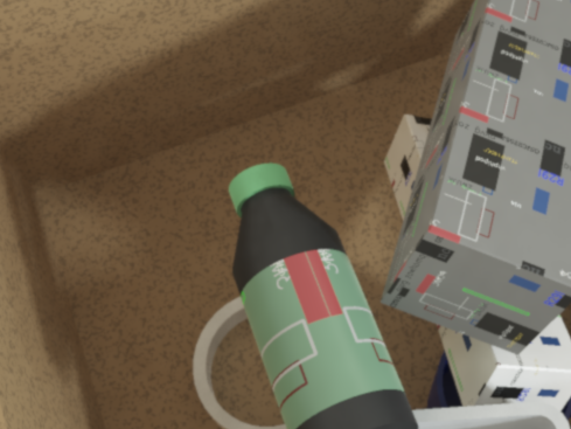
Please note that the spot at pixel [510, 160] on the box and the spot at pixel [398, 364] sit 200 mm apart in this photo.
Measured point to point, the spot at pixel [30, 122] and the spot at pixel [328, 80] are 178 mm apart.
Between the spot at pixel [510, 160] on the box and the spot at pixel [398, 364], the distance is 200 mm.
